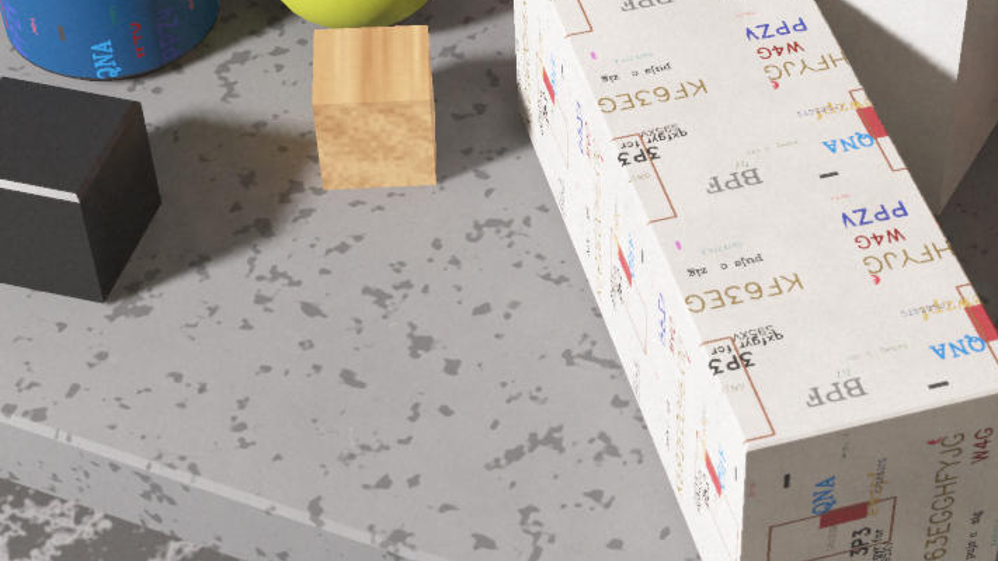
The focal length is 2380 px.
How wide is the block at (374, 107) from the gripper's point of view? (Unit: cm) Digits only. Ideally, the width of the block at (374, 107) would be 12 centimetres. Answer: 3.3
